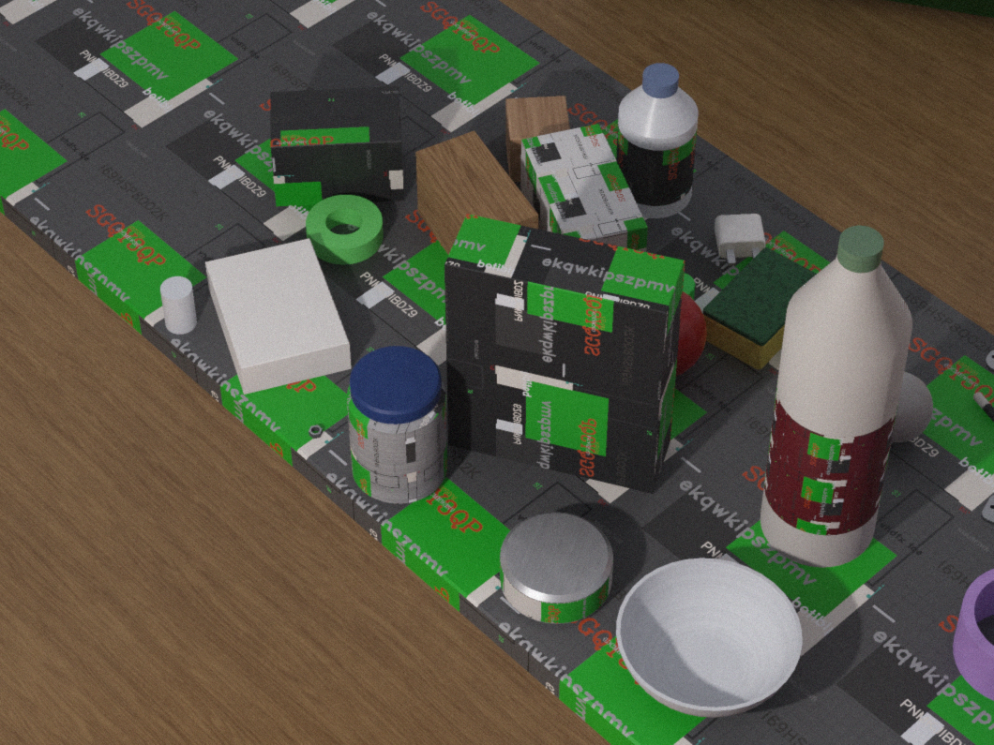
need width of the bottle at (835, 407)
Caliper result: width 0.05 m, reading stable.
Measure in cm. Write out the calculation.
Actual size ≈ 5.0 cm (from the question)
So the width is 5.0 cm.
